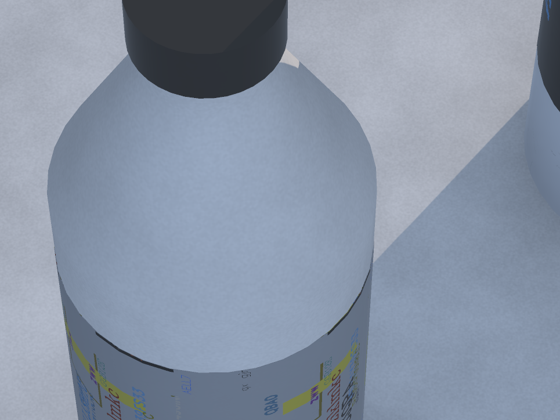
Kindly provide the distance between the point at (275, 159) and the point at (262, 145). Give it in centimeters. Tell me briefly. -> Just about 0.4 centimetres.
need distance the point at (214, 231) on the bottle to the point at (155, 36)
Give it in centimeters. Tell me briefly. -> Approximately 4.6 centimetres.
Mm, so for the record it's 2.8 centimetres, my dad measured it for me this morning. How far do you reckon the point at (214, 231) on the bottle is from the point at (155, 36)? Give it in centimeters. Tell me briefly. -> It's 2.8 centimetres.
